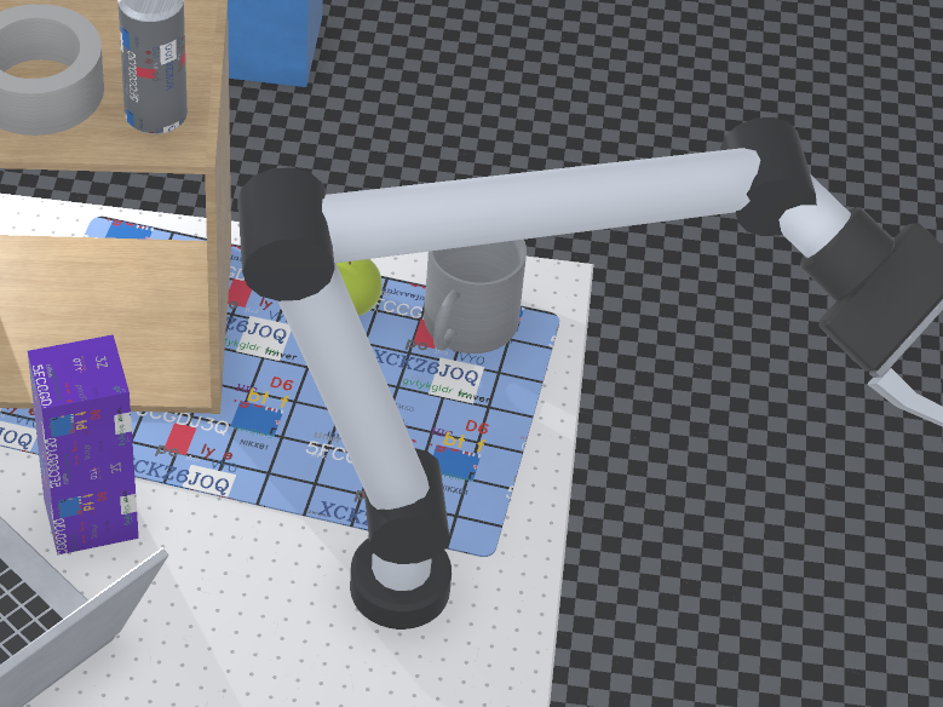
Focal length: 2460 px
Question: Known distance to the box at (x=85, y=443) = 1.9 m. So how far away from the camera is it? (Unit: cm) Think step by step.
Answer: Depth ≈ 190.0 cm (given)
So the depth is 190.0 cm.
